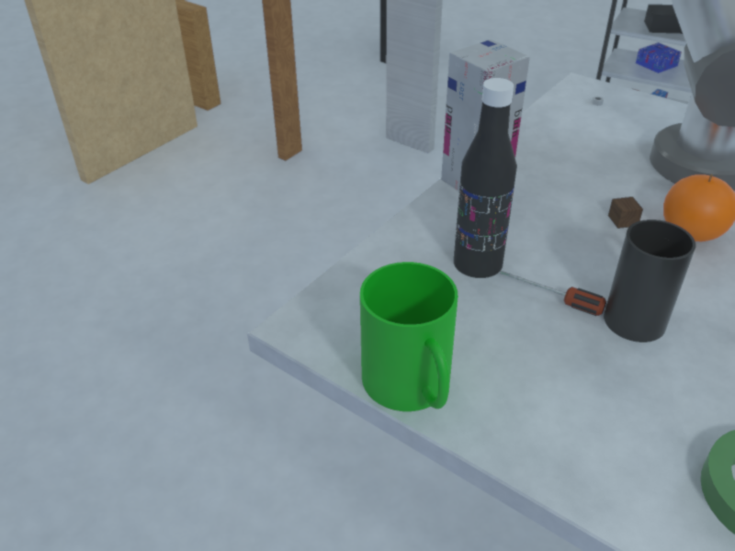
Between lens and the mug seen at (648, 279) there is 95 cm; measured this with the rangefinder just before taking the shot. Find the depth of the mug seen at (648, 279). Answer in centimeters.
95 cm
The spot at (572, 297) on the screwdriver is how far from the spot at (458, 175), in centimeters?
about 35 cm
